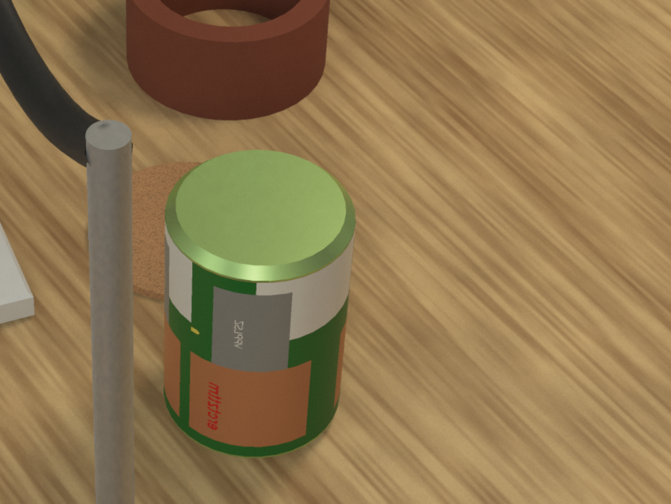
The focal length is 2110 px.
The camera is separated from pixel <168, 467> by 86.1 cm.
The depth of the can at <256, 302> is 79.9 cm.
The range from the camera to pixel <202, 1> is 107.5 cm.
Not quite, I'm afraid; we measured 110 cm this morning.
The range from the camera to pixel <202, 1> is 110 cm.
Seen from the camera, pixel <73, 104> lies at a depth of 61.7 cm.
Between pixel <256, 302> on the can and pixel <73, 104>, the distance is 21.5 cm.
